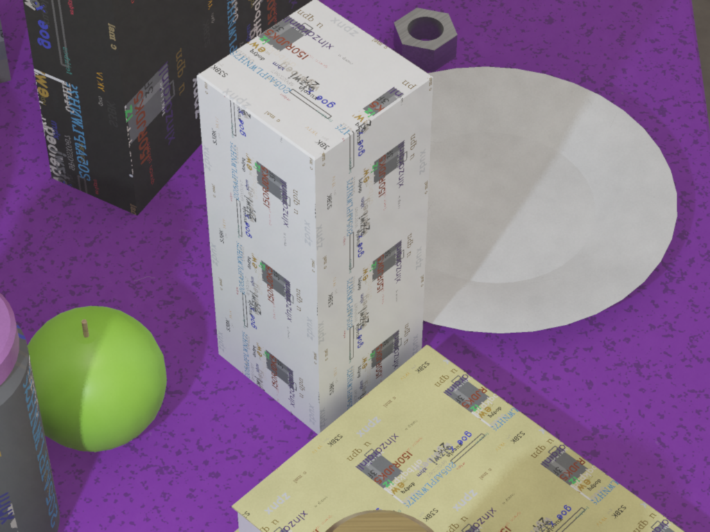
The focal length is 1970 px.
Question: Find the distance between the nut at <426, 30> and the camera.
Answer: ~1.126 m

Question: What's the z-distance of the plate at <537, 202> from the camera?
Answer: ~1.04 m

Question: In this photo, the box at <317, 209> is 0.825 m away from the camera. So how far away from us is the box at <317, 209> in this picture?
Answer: 0.825 m

